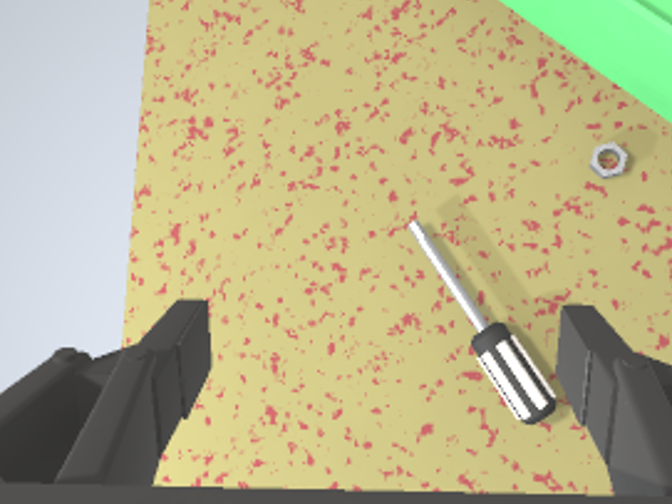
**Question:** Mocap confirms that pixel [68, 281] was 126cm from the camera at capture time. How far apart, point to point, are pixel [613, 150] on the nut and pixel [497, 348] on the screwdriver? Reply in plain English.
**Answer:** 12cm

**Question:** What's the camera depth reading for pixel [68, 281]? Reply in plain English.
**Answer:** The depth is 126cm.

